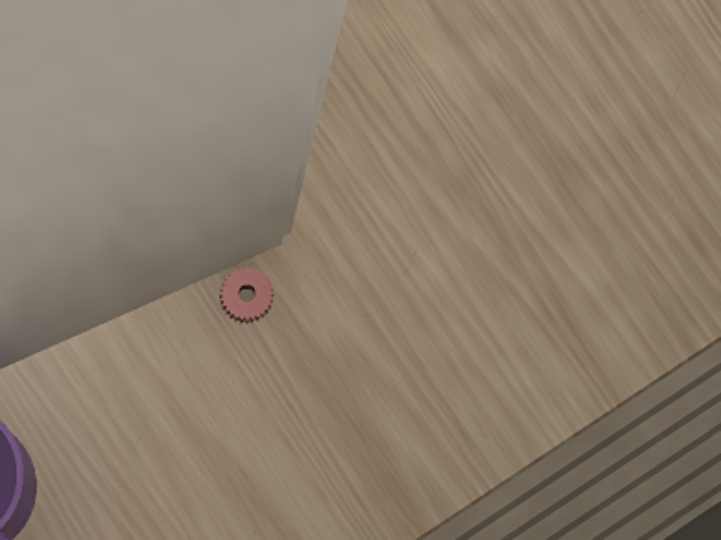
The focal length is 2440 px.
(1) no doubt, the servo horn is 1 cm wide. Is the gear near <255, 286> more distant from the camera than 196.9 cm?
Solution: no
